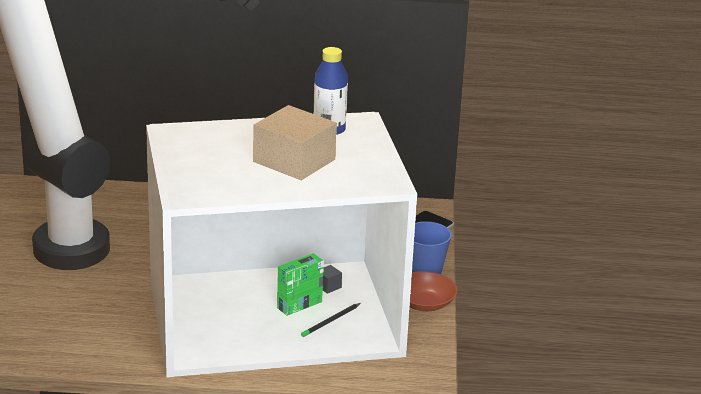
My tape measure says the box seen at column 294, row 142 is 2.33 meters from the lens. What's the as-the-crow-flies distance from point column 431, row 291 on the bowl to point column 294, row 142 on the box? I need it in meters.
0.44
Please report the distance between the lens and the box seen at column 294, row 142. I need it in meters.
2.33
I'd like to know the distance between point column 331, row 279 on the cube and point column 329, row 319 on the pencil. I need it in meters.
0.09
